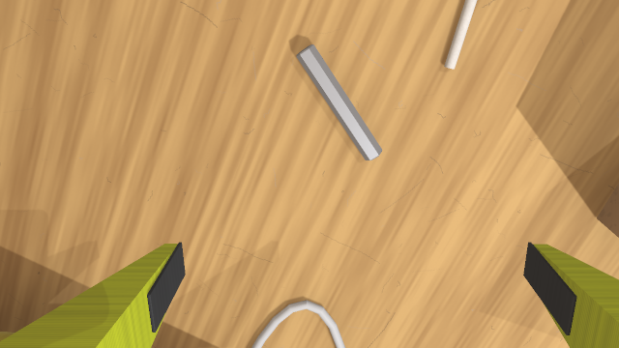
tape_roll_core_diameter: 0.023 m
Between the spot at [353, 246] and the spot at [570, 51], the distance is 0.121 m.
